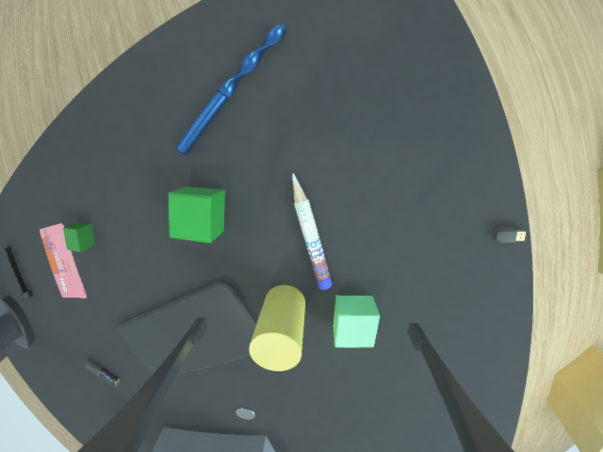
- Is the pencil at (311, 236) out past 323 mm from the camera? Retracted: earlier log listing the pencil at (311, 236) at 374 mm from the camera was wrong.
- no
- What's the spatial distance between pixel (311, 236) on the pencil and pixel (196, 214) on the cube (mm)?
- 80 mm
